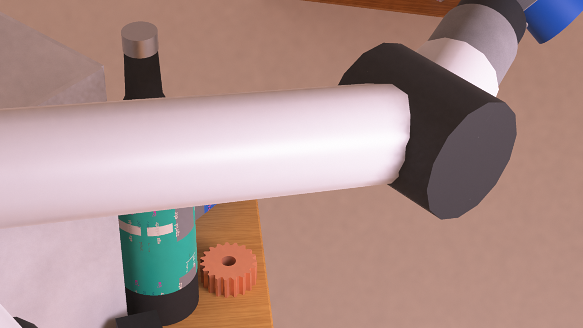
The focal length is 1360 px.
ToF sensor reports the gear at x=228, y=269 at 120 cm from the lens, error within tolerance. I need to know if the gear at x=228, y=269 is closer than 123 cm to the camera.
Yes
